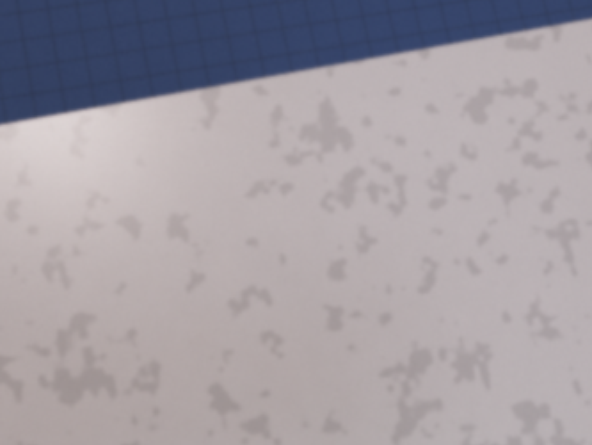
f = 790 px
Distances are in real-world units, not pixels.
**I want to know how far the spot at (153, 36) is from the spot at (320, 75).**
5 cm.

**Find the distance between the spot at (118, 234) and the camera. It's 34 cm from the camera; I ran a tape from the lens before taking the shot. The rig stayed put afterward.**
34 cm.

